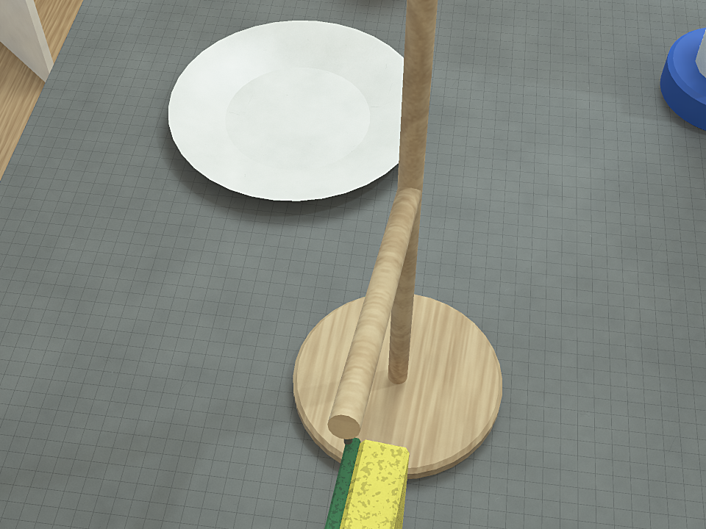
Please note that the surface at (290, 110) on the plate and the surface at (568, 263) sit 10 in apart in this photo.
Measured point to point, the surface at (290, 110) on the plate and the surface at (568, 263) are 10 in apart.
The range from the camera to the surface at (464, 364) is 26 in.
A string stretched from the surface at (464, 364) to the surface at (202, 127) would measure 11 in.
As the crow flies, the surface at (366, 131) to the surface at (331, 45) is 4 in.
